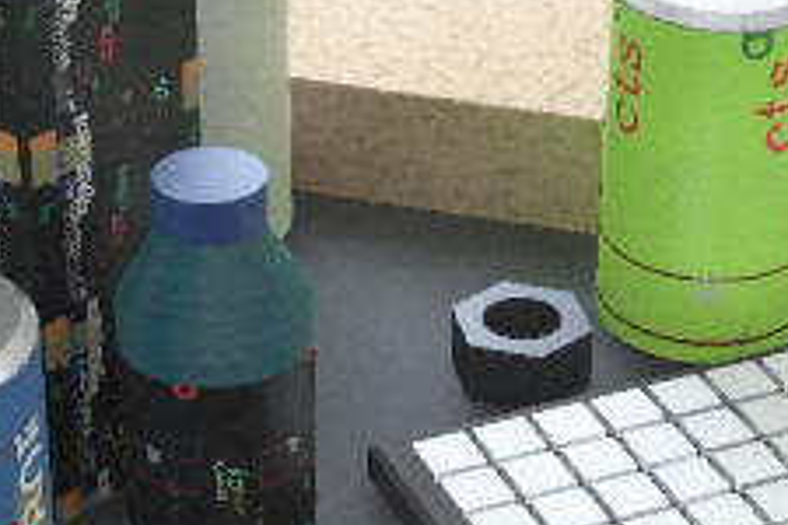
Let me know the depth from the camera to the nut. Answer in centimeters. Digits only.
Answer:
80.5
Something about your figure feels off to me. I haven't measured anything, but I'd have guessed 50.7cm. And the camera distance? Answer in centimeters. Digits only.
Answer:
80.5
